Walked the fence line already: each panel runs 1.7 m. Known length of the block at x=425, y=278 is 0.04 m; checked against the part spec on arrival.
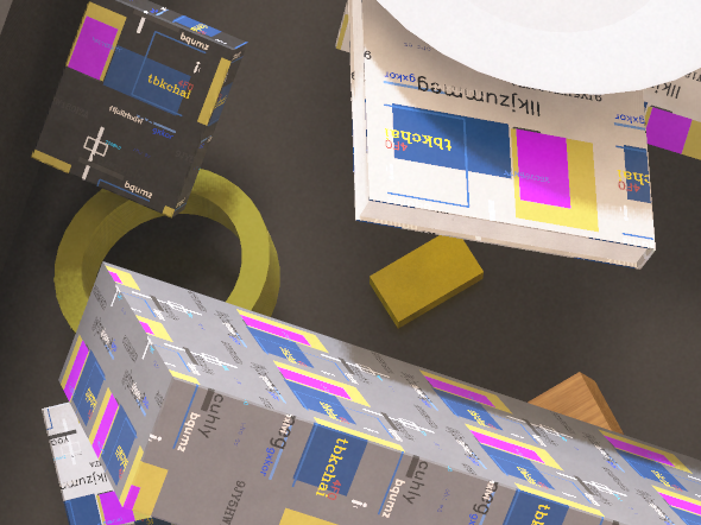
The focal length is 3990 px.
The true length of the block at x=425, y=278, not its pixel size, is 0.04 m.
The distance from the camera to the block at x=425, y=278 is 1.57 m.
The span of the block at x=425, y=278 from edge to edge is 0.02 m.
